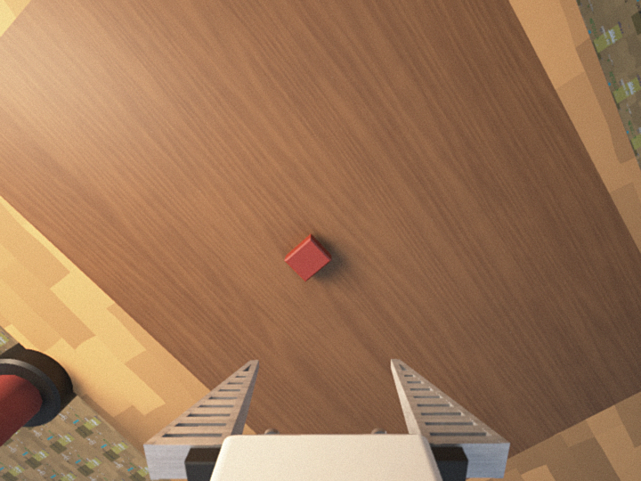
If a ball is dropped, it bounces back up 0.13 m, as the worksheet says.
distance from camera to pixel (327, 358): 0.335 m
